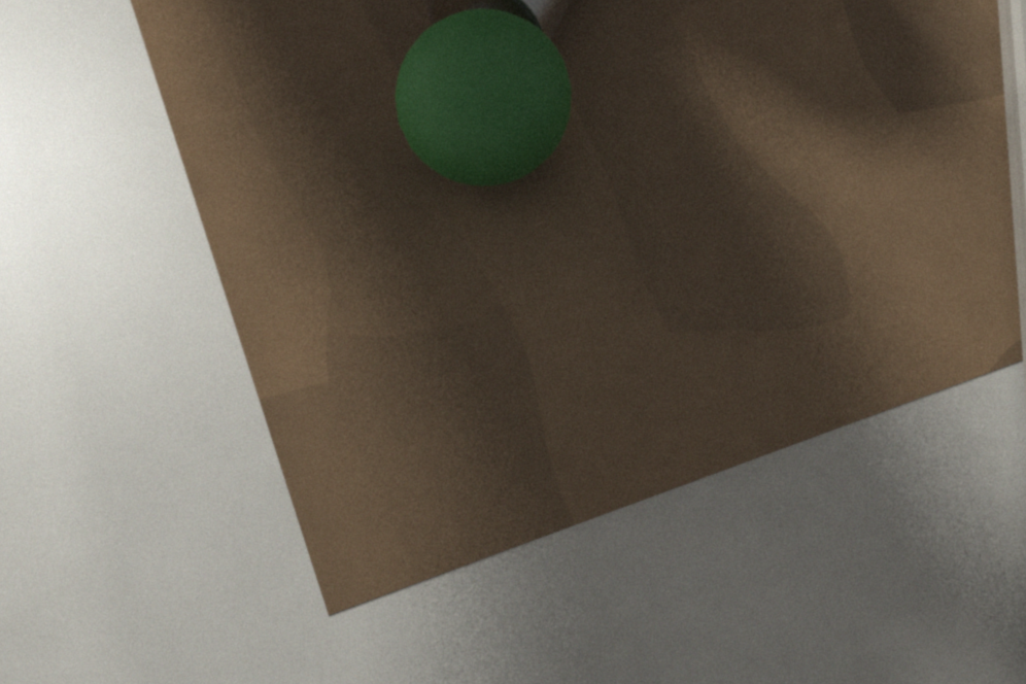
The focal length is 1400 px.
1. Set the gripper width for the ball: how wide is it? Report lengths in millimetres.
41 mm.
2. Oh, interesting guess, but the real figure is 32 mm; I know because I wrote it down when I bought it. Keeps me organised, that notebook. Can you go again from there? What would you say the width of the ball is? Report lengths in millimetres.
32 mm.
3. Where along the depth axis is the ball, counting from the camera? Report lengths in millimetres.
249 mm.
